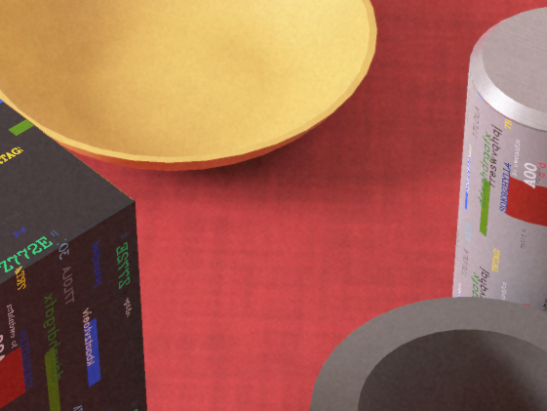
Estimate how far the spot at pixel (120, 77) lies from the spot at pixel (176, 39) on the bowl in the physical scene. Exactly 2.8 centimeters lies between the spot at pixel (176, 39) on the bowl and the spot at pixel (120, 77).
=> 2.8 centimeters
